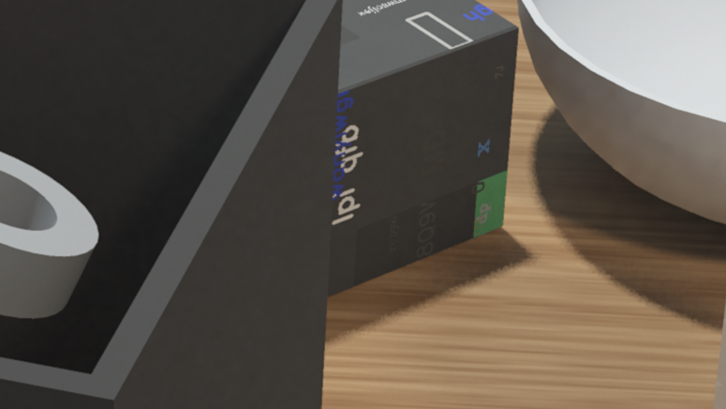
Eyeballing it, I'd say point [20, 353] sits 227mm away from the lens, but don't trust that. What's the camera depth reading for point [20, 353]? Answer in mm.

1040mm, roughly.

